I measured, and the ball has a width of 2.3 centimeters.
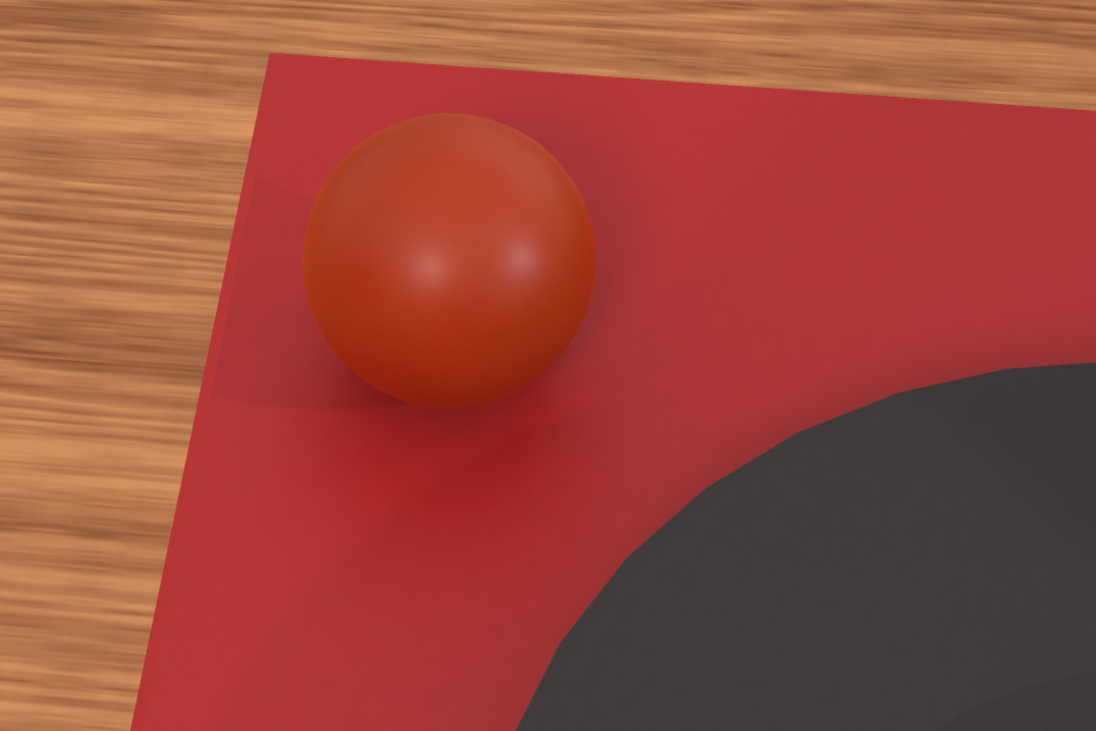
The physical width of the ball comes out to 2.3 centimeters.
